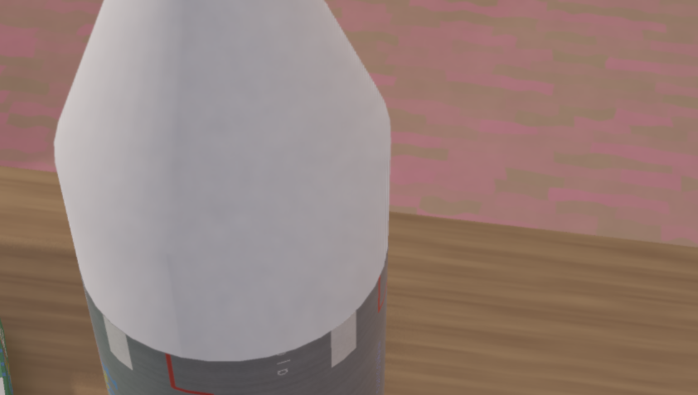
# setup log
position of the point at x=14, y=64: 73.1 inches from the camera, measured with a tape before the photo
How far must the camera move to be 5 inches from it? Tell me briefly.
Going by the figure you gave, it's 68.1 inches.
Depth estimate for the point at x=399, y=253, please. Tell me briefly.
That's 20.6 inches.
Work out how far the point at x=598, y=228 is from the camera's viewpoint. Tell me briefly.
That's 64.7 inches.
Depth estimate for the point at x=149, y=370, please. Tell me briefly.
The depth is 12.3 inches.
